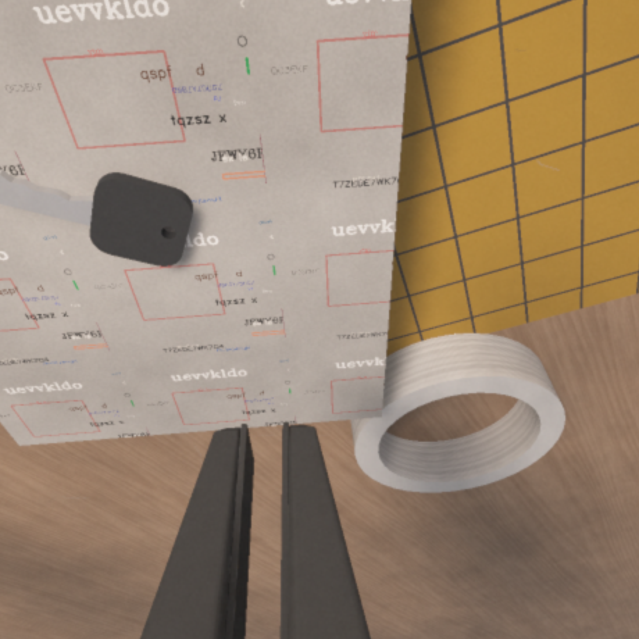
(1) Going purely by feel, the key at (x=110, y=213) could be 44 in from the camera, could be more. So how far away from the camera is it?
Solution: 5.3 in
